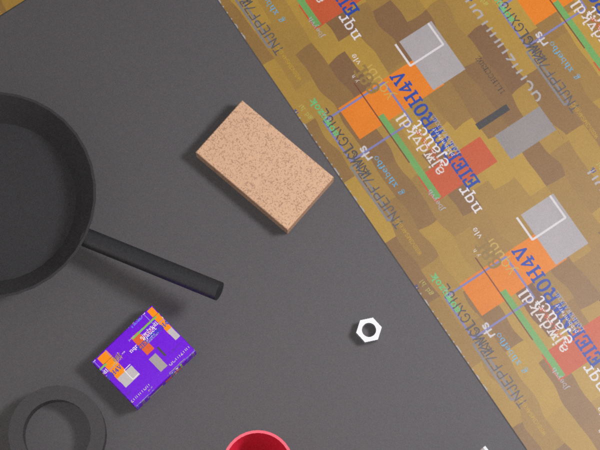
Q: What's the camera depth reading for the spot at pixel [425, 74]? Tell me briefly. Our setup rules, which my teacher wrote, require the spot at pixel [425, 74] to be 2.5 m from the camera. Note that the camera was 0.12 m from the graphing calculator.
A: Somewhere near 3.08 m.
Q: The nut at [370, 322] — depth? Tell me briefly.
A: 2.36 m, roughly.
